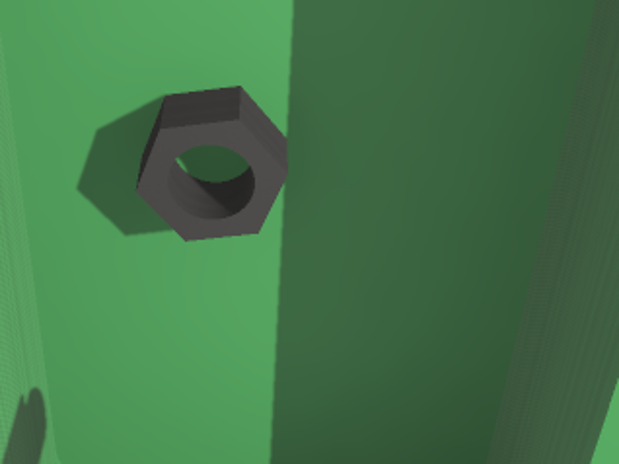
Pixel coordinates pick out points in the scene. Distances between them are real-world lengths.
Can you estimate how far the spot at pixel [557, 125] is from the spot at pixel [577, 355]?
35 mm
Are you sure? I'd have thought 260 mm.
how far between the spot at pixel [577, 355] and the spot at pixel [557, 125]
35 mm
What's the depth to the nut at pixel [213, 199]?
163 mm
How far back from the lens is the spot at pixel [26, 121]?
160 mm
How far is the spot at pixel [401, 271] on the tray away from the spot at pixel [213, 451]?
54 mm
